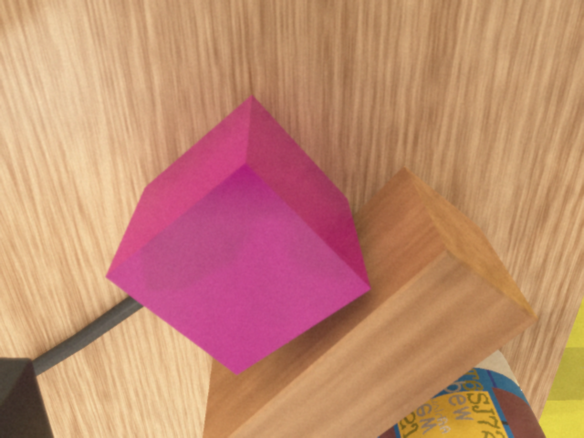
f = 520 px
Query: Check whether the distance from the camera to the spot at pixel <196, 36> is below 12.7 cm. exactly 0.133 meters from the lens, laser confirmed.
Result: no
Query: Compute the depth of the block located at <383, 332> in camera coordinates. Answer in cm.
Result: 12.8 cm
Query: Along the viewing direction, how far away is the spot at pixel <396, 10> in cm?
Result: 13.1 cm
